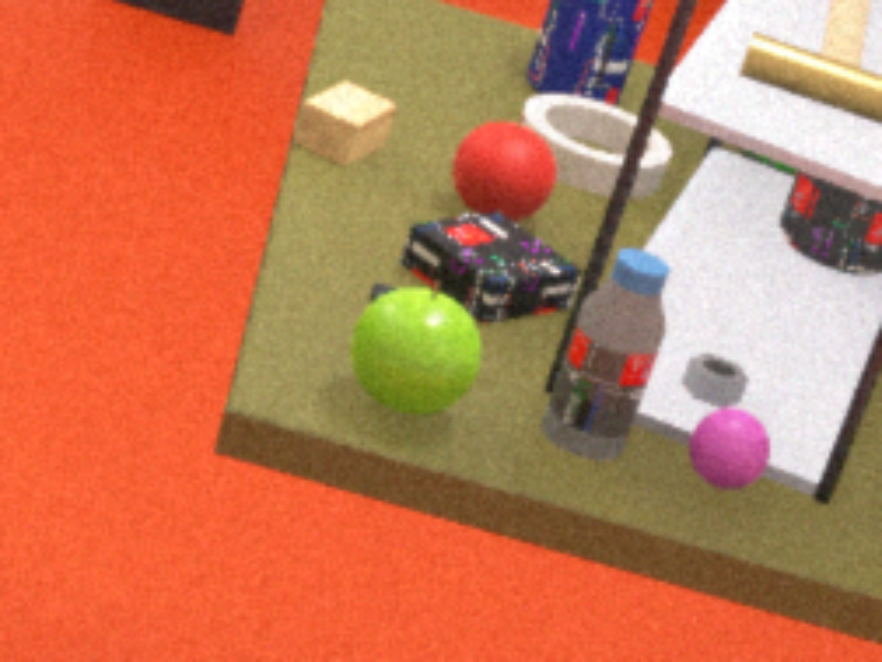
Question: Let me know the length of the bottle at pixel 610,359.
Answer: 0.4 feet

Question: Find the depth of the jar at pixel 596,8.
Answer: 7.6 feet

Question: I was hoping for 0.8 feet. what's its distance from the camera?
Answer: 7.6 feet

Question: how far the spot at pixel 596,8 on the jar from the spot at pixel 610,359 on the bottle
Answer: 1.7 feet

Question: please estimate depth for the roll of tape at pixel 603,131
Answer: 7.6 feet

